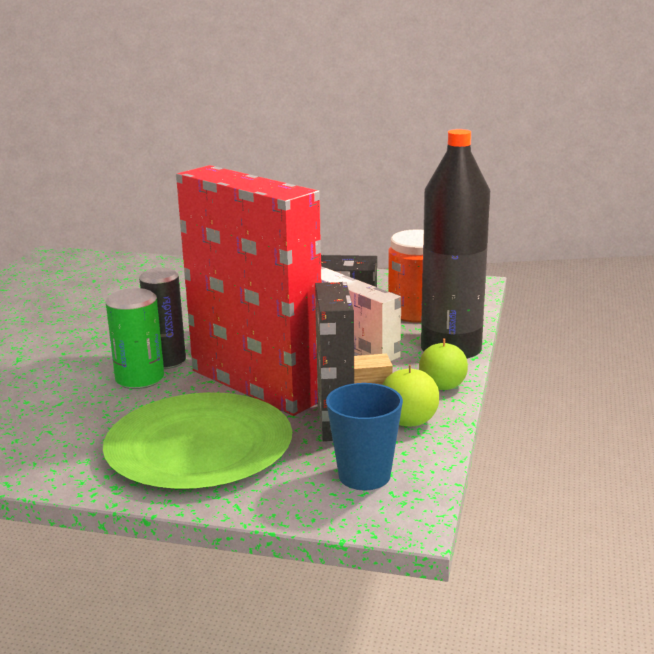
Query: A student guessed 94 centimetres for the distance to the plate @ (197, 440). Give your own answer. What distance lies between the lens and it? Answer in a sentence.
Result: I'd say 112.3 centimetres.
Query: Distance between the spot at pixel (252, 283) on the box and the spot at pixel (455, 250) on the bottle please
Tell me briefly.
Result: Close to 28.6 centimetres.
